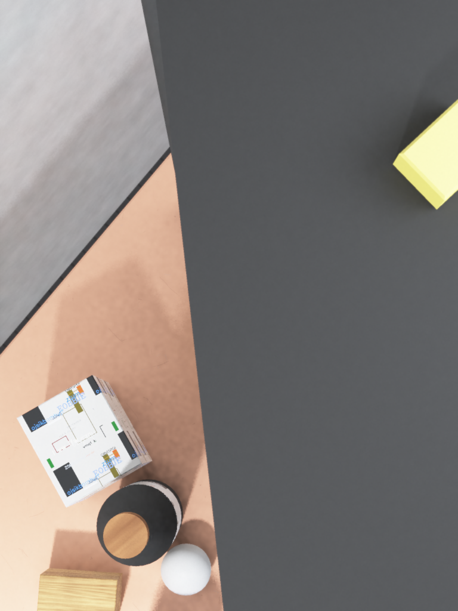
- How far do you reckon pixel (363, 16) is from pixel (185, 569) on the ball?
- 59.7 centimetres.
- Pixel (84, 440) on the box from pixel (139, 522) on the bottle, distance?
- 13.1 centimetres.
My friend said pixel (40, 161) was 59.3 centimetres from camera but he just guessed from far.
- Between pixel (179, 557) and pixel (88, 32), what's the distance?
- 58.8 centimetres.
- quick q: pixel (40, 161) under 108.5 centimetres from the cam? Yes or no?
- No.
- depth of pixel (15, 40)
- 109.6 centimetres.
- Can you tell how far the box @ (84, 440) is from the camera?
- 89.5 centimetres.
